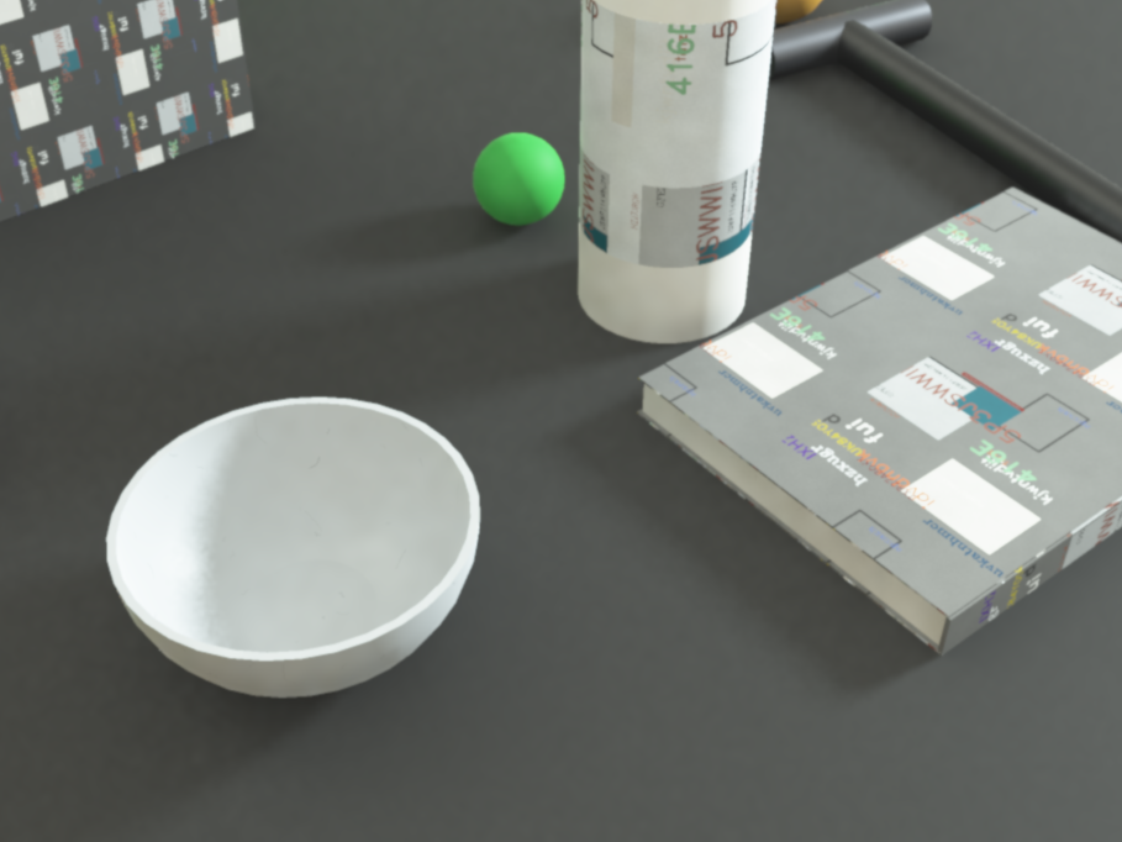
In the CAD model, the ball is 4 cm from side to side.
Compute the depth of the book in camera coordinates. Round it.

Along the camera's viewing axis, the book is 53 cm out.

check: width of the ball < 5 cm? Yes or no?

yes

